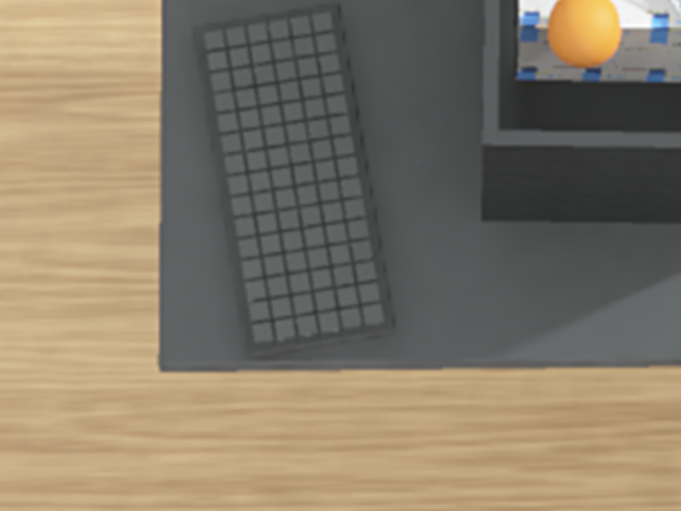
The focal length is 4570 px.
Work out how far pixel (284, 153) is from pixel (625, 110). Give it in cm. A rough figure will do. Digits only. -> 30
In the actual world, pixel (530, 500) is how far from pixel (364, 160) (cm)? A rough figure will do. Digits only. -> 80
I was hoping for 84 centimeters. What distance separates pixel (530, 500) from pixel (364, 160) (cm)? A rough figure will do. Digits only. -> 80
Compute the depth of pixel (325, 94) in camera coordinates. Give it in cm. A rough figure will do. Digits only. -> 395
